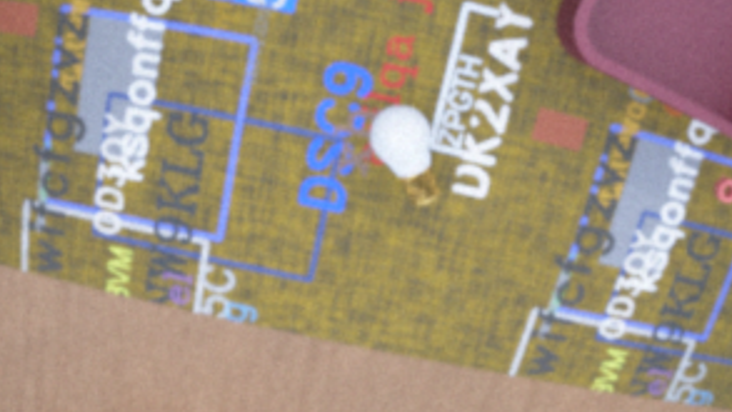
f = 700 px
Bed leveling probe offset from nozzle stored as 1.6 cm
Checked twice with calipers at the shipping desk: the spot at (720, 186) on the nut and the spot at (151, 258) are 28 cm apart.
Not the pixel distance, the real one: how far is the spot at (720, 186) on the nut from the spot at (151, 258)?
28 cm.

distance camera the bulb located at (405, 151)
28.6 cm.

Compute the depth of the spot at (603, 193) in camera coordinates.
31.8 cm.

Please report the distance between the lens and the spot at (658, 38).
29.2 cm.

